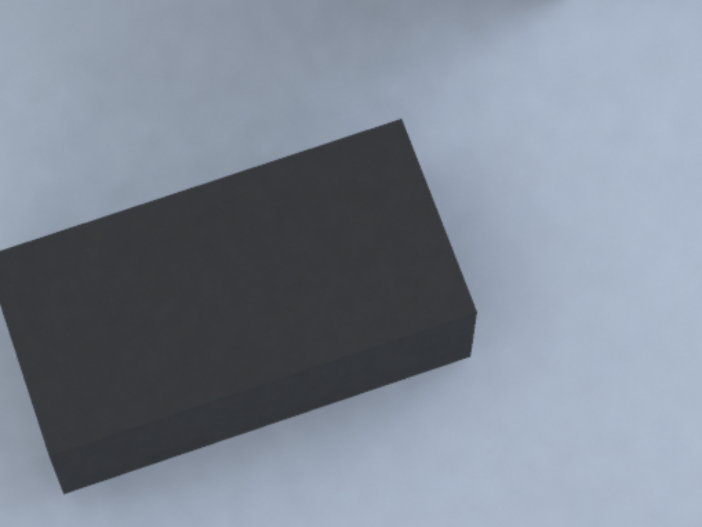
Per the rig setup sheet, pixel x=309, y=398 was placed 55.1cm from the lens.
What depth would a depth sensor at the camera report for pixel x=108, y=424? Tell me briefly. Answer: It's 52.8cm away.
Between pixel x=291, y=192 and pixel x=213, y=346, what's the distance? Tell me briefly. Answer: Straight line: 3.5cm.
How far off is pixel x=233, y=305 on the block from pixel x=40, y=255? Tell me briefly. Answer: I get 3.9cm.
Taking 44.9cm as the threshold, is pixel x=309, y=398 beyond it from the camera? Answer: yes
